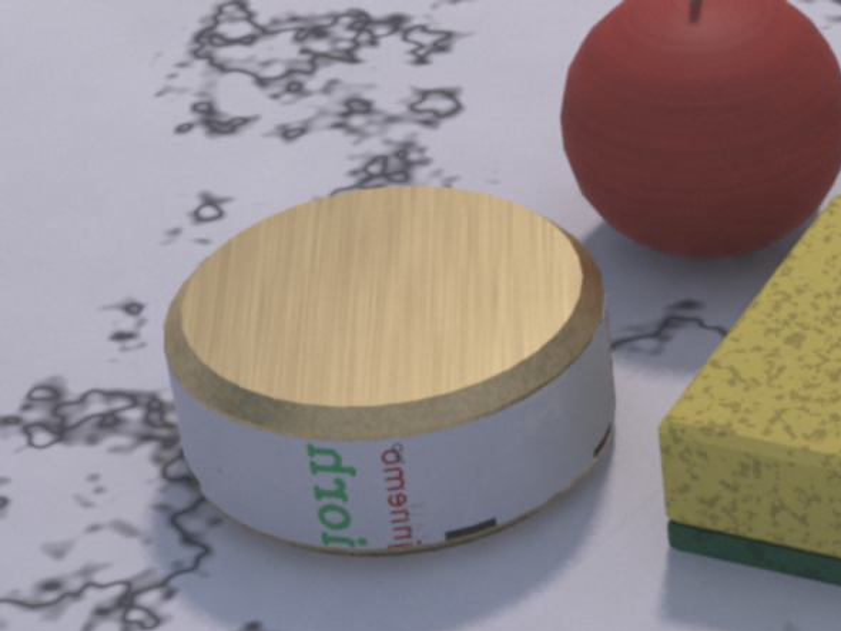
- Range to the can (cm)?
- approx. 66.3 cm
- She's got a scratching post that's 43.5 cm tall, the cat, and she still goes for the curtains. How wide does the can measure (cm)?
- approx. 8.2 cm
